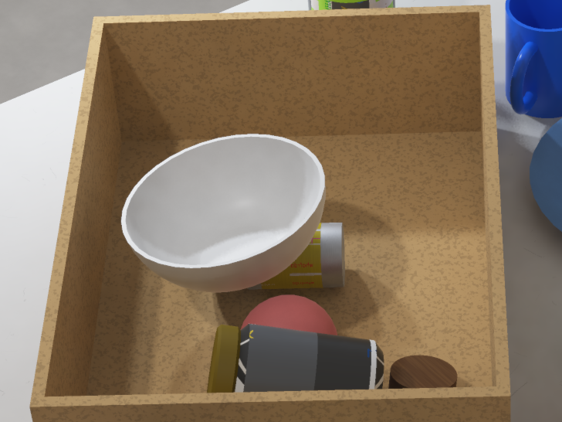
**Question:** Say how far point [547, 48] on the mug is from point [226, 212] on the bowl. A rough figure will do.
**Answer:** Approximately 0.3 m.

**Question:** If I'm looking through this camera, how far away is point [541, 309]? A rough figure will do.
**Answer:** Approximately 1.6 m.

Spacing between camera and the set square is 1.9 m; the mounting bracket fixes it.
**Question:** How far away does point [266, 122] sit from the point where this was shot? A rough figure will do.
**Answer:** Approximately 1.7 m.

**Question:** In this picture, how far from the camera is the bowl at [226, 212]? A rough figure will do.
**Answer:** Approximately 1.6 m.

